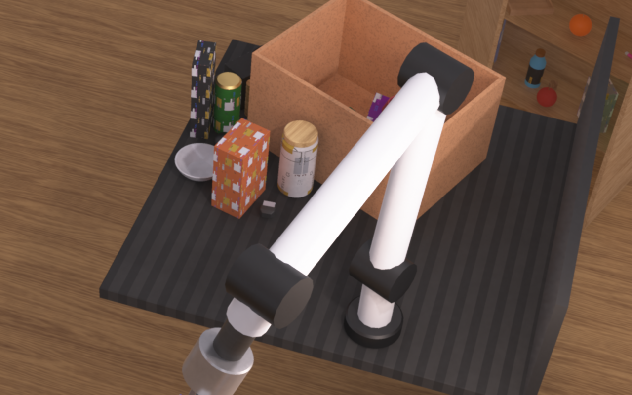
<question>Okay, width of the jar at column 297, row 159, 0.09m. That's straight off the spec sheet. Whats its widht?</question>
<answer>0.09m</answer>
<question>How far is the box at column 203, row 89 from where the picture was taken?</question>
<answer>around 3.36m</answer>
